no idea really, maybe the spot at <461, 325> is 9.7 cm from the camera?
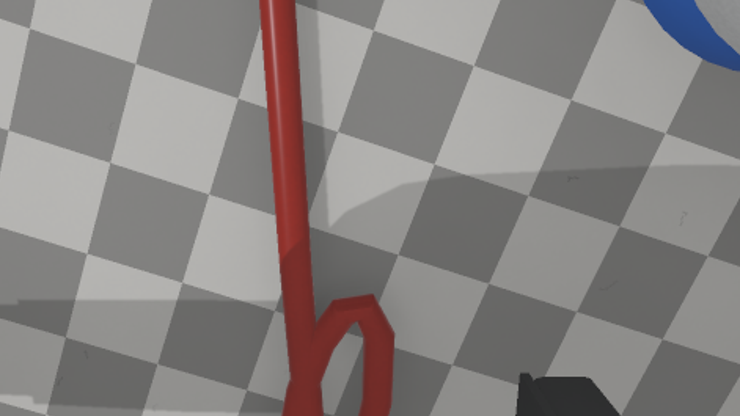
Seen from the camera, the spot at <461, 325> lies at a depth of 12.4 cm.
